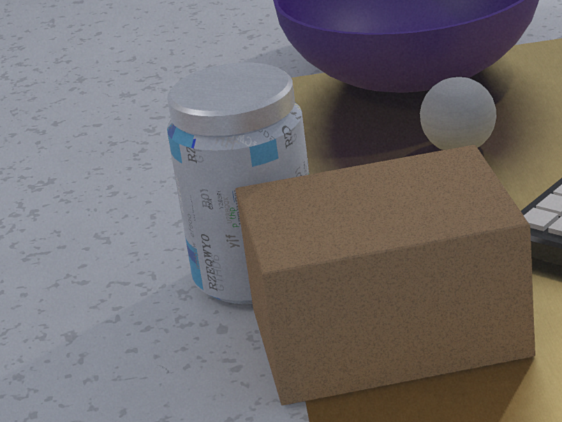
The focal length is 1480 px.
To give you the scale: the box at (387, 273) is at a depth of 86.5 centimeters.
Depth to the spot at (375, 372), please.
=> The depth is 89.5 centimeters.
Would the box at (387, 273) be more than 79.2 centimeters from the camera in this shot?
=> yes
